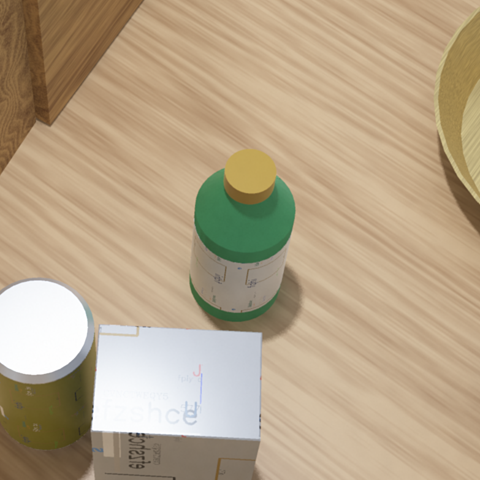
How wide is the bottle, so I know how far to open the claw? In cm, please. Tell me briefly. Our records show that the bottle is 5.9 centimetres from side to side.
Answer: 5.9 cm
